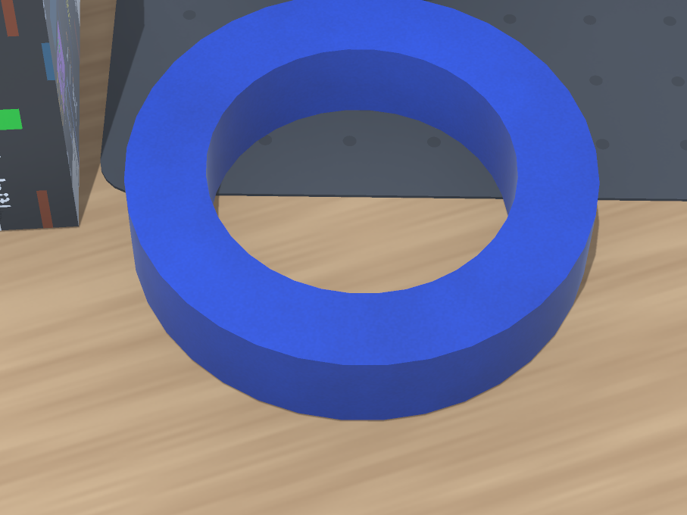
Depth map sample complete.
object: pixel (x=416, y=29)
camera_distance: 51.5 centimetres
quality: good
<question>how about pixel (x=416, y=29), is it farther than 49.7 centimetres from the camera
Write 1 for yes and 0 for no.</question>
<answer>1</answer>
